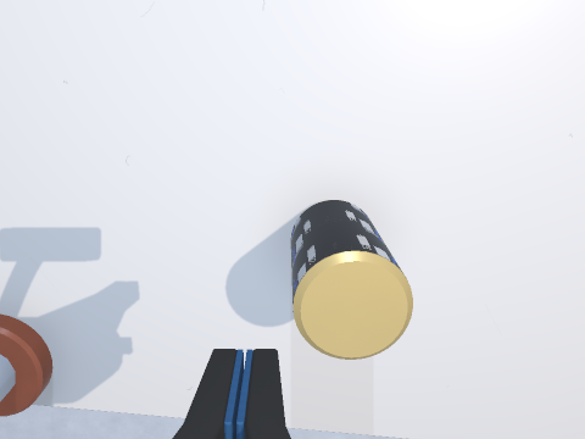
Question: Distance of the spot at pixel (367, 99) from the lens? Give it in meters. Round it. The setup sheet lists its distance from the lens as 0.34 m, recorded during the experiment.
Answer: 0.34 m.

